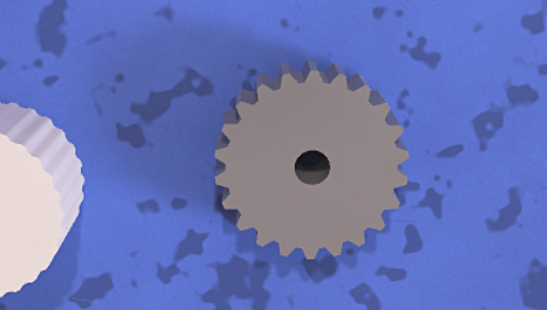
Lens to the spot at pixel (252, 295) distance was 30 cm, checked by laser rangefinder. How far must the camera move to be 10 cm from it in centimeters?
It works out to 20 cm.
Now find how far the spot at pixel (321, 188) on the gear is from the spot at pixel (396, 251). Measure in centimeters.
4.2 cm
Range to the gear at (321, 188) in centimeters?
27.1 cm from the camera.
